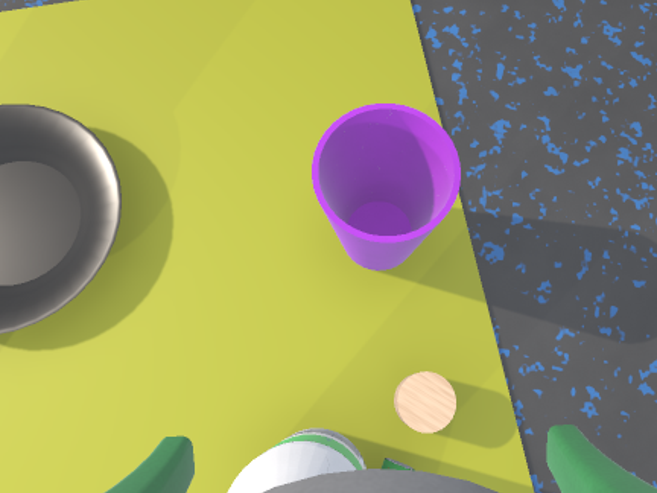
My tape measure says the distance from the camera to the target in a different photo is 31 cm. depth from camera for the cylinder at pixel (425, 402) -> ~30.3 cm
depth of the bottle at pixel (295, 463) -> ~22.2 cm
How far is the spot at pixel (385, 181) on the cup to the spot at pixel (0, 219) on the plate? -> ~24.3 cm
